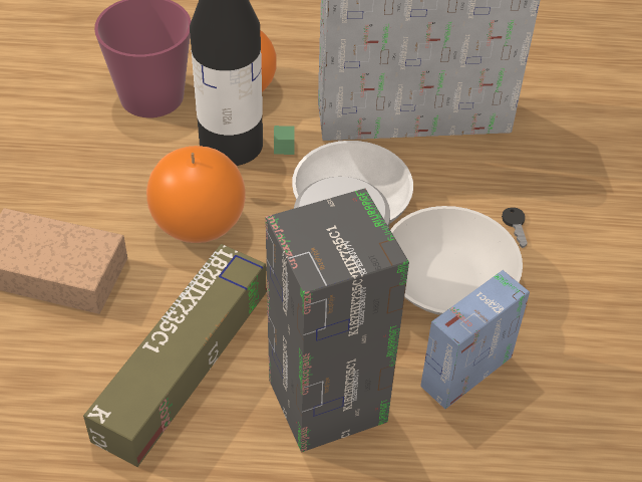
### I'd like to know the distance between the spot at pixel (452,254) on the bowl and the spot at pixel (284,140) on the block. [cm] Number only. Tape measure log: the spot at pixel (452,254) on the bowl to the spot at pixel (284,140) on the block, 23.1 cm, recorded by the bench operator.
23.1

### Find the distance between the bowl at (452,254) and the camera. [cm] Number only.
112.6

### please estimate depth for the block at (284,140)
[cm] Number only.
120.5

